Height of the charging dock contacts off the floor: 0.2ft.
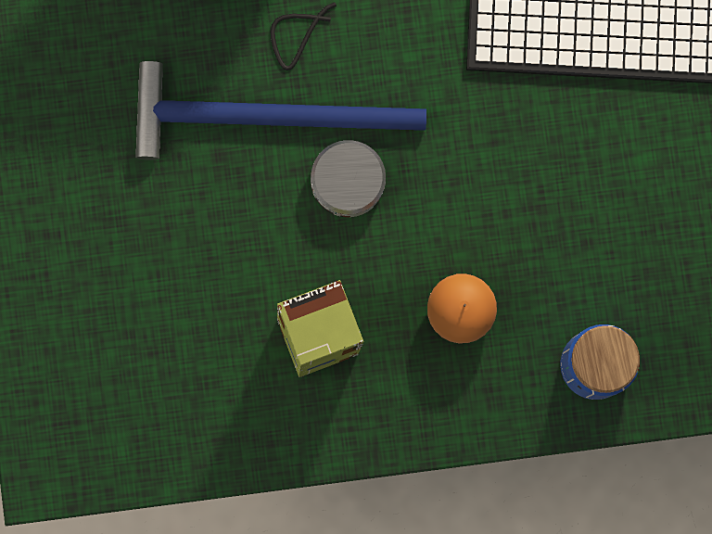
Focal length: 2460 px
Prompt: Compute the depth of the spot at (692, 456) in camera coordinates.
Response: 11.3ft.

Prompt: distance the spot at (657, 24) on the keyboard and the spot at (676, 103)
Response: 0.3ft.

